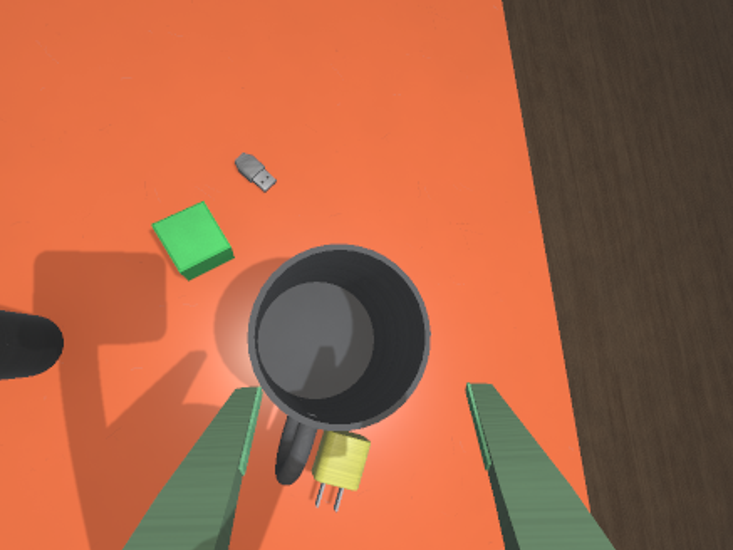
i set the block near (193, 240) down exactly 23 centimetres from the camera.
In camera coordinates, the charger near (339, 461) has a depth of 23.6 centimetres.
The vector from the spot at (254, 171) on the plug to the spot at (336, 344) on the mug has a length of 13.3 centimetres.
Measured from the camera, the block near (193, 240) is 23 centimetres away.
